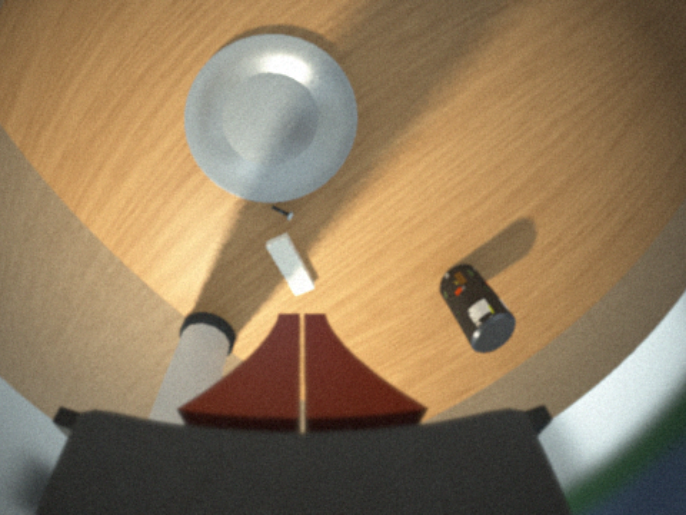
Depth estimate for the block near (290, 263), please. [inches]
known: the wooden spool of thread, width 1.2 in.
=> 14.7 in
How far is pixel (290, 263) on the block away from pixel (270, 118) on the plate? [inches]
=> 7 in
